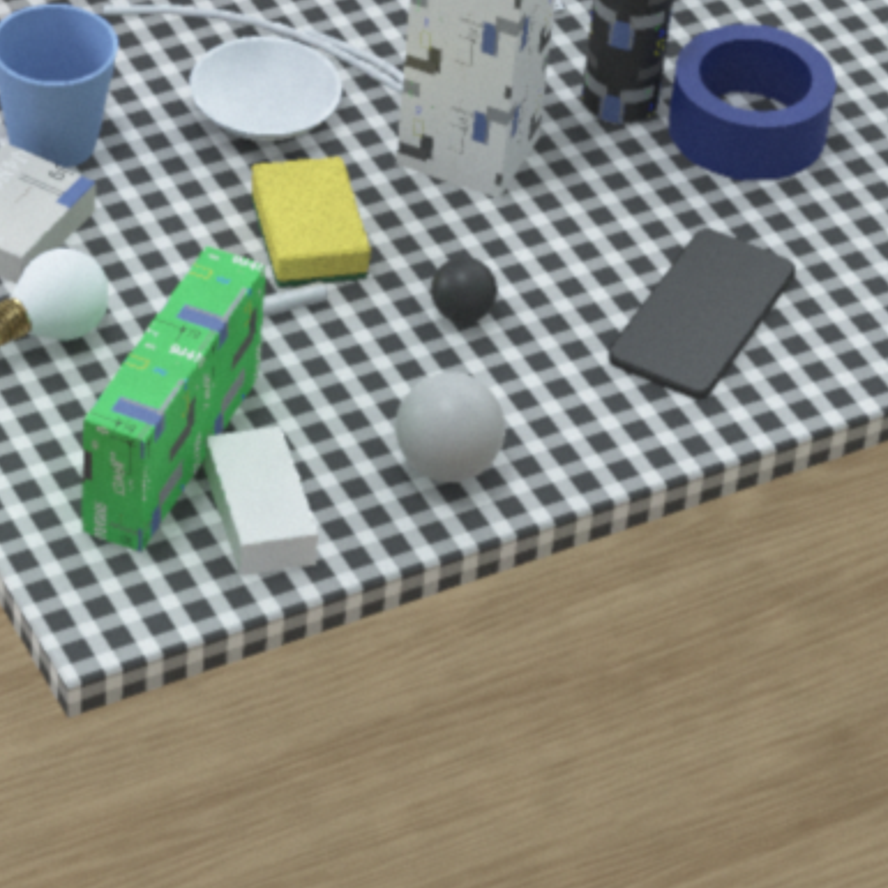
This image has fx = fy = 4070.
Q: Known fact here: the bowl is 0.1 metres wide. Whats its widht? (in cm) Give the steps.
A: Actual size ≈ 10.0 cm (given)
There's nothing to calculate: the width is 10.0 cm.
